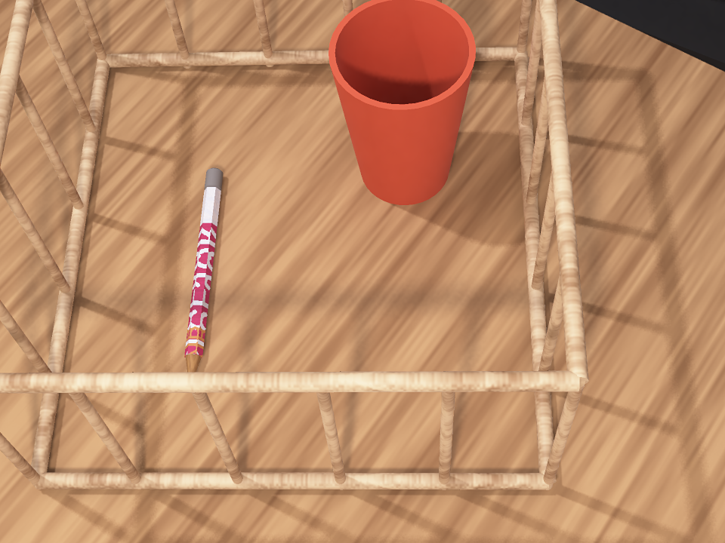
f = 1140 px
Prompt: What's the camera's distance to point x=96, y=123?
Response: Approximately 24.1 in

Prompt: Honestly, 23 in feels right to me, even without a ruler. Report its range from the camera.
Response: Approximately 24.1 in

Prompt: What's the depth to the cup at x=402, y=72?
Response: Approximately 22.4 in

